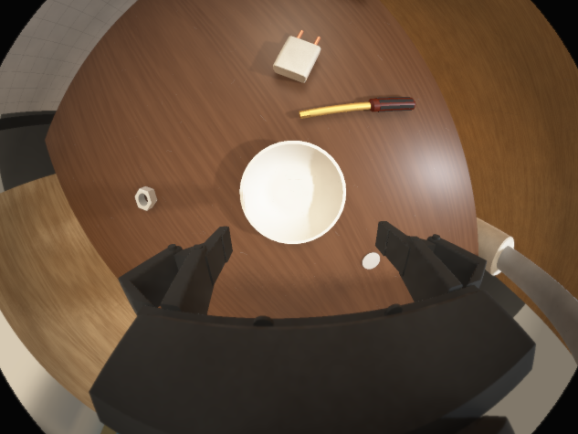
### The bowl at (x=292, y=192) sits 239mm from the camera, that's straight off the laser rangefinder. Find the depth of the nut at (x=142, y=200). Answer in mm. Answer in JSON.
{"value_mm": 238}

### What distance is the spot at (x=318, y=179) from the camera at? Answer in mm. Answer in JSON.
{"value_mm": 233}

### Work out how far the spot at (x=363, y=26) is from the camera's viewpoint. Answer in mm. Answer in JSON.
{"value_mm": 167}

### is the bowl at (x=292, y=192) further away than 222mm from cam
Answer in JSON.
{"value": true}

